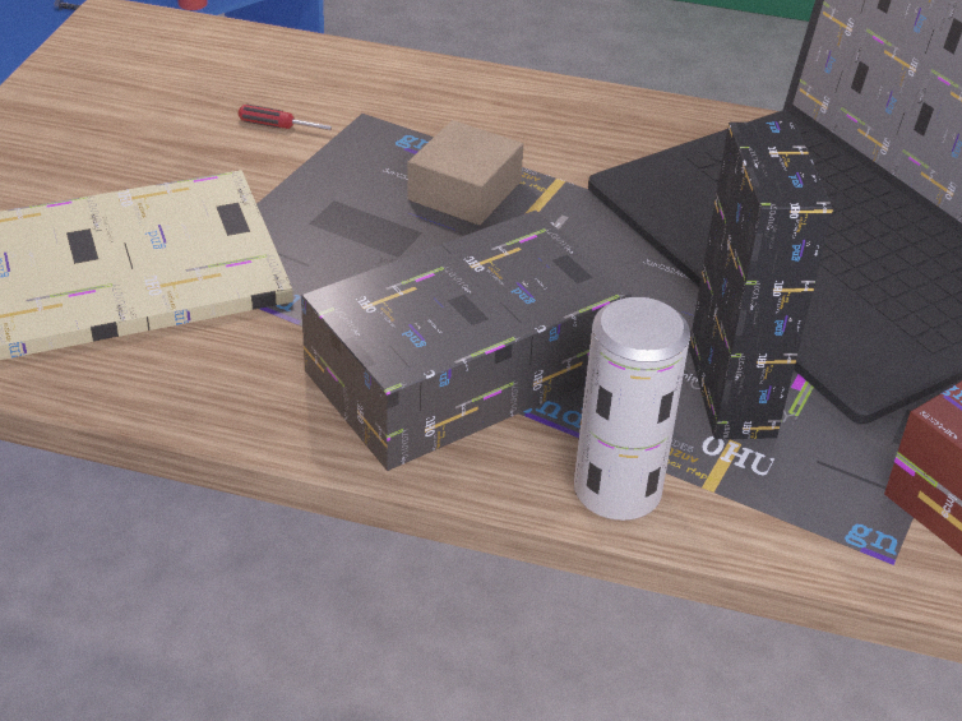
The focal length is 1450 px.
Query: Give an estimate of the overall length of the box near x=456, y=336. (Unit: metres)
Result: 0.195 metres.
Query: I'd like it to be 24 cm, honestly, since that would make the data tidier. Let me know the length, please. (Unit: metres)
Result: 0.195 metres.
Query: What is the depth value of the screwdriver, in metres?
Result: 1.159 metres.
